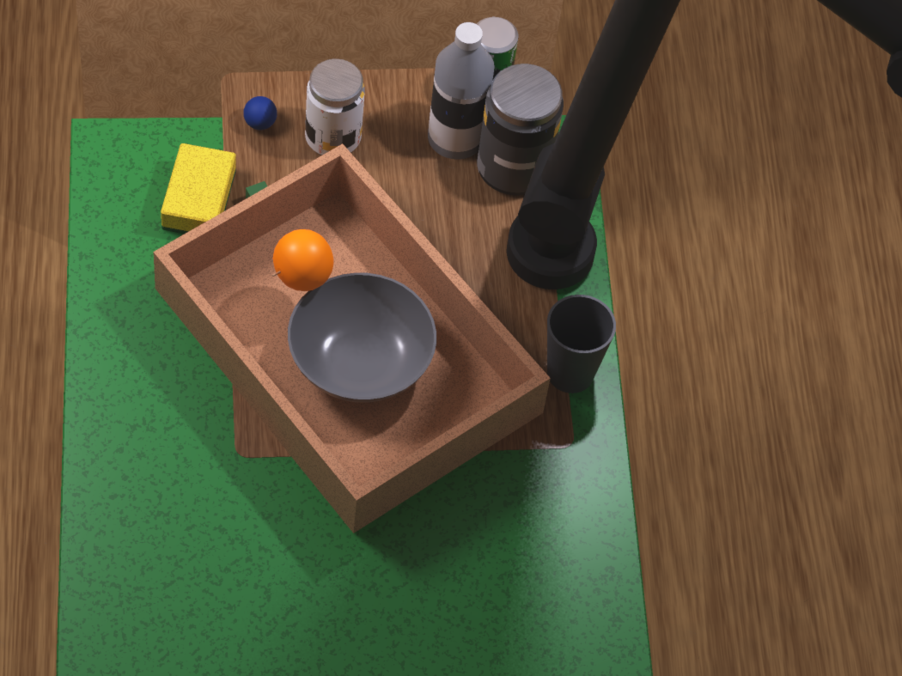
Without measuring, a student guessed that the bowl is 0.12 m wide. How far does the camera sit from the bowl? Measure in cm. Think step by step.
Actual size ≈ 15.4 cm
Endpoints: (314, 289), (410, 385)
Size in the image = √((410 − 314)² + (385 − 289)²) = 136 px
Focal length ≈ 2510 px
Distance from the camera = focal length × actual size ÷ size in the image = 2510 × 15.4 ÷ 136 = 284.2 cm
